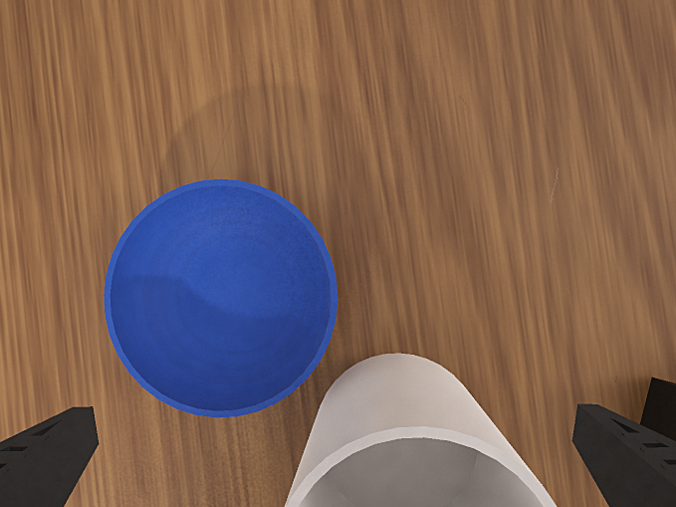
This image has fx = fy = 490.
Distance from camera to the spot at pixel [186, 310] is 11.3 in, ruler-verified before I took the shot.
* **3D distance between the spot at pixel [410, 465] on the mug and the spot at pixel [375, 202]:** 6 in
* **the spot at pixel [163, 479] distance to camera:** 11.4 in
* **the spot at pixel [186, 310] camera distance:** 11.3 in
